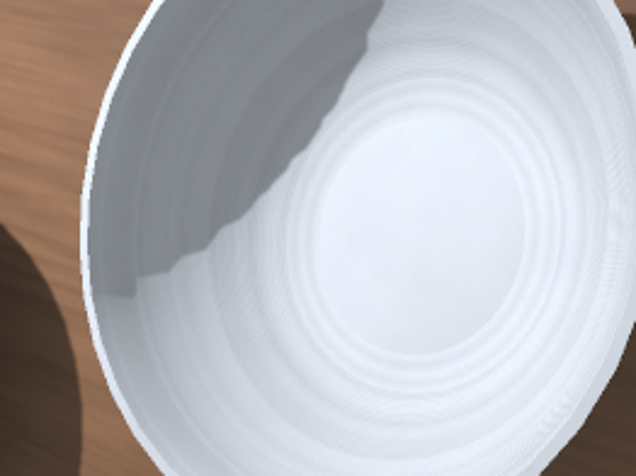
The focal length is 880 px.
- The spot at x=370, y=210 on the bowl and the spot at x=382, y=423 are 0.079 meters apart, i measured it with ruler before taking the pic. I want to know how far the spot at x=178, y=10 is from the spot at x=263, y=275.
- about 0.096 meters
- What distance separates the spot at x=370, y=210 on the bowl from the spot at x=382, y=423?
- 0.079 meters
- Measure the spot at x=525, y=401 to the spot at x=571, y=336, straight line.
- about 0.025 meters
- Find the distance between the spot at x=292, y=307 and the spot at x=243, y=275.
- about 0.022 meters
